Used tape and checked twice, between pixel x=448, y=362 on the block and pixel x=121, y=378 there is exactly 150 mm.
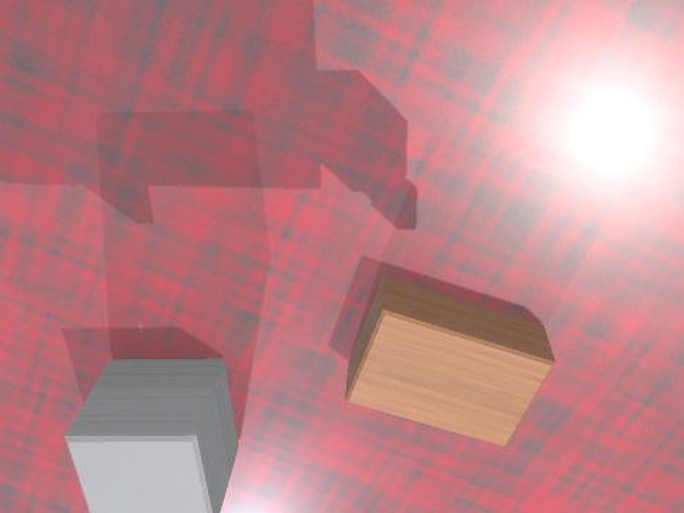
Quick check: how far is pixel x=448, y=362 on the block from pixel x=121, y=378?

150 mm

